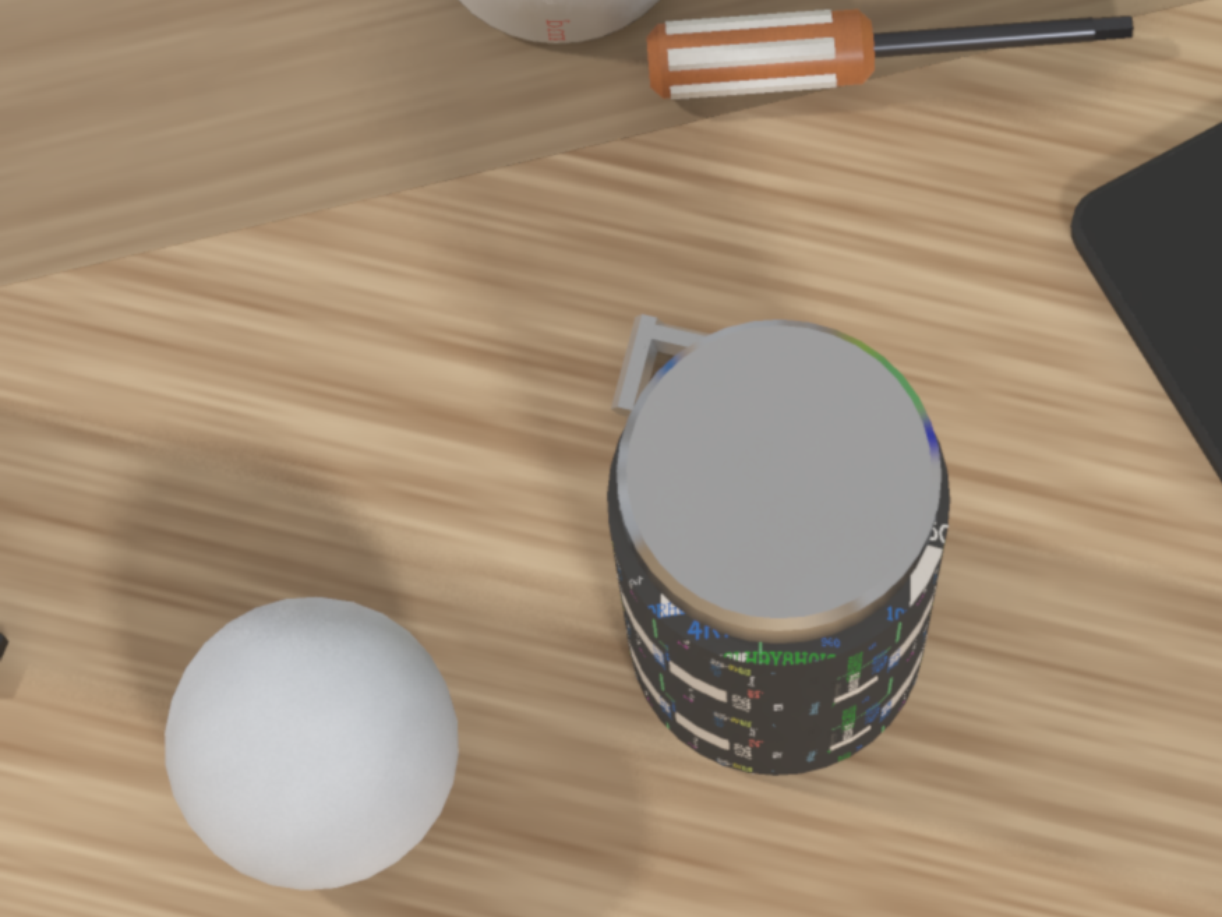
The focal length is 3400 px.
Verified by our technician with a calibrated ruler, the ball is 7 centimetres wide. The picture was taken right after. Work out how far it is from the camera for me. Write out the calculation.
Actual size = 7.0 cm (from the question)
Endpoints: (202, 840), (420, 646)
Apparent size = √((420 - 202)² + (840 - 646)²) = 292 px
Depth = focal length × actual size / apparent size = 3400 × 7.0 / 292 = 81.5 cm
